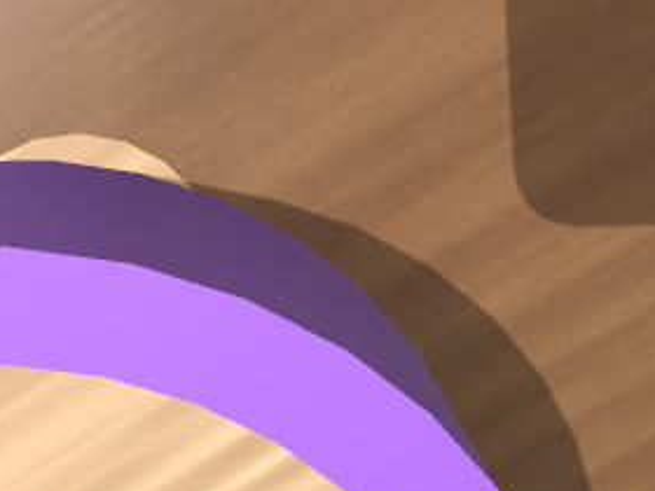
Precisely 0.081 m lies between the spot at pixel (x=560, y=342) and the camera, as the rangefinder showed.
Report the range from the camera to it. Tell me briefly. From what you told me, 0.081 m.
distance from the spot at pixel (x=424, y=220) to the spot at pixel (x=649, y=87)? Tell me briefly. 0.019 m
